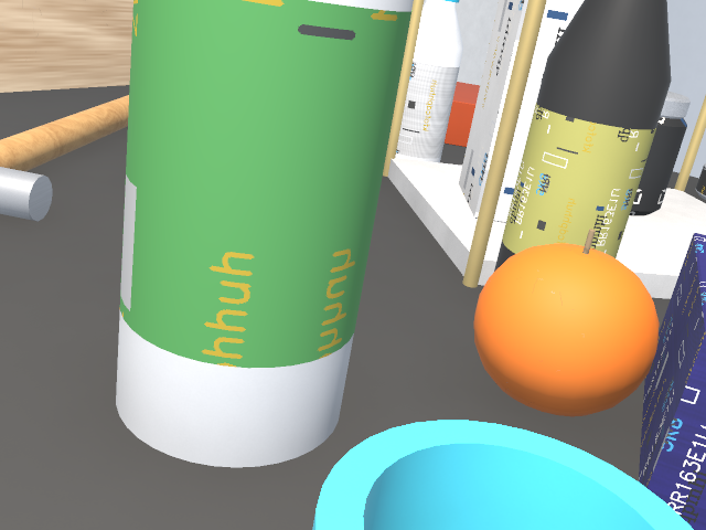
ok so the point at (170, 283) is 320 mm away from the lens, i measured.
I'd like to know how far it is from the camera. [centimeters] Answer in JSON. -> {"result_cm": 32}
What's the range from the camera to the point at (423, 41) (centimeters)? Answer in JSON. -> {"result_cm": 86}
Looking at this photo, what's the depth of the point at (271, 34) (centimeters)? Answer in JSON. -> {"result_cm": 27.6}
